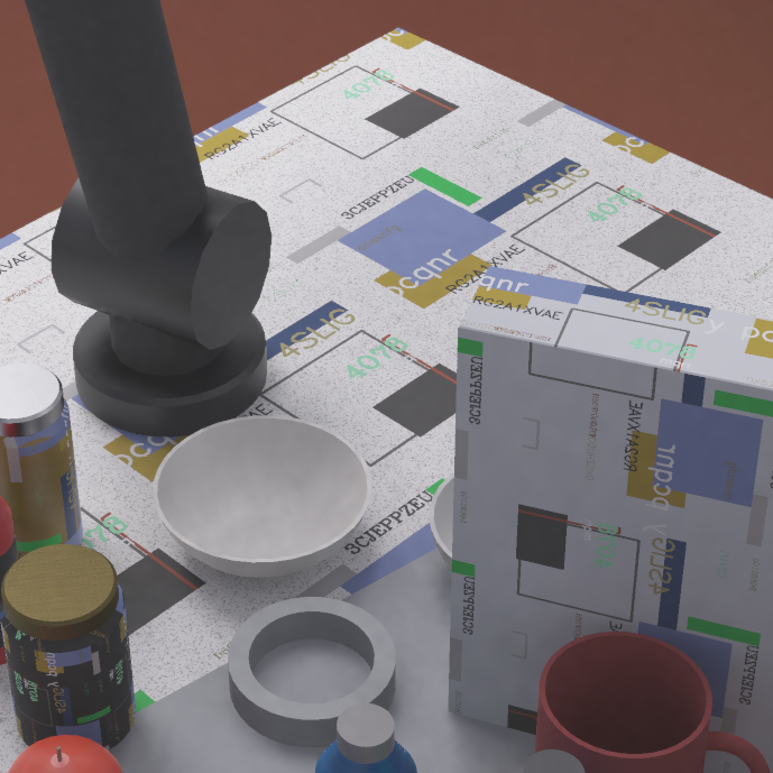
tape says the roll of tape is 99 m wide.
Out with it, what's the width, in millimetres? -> About 99 millimetres, going by the photo. Is 99 m a typo?
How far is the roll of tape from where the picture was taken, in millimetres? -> 1320 millimetres
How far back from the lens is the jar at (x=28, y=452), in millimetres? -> 1326 millimetres
